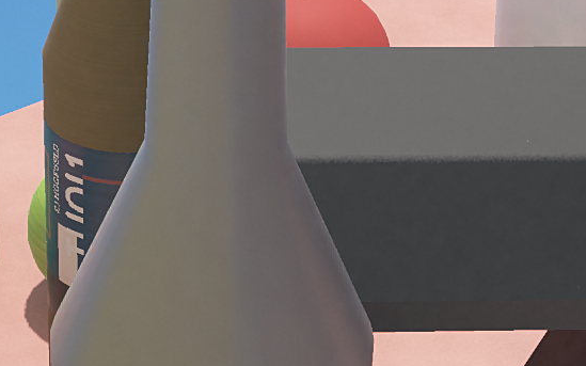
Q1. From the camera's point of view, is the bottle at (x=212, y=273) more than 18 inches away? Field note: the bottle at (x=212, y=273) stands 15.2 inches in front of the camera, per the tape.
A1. No.

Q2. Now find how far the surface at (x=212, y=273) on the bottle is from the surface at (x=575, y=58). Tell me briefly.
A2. It comes to 7.7 inches.

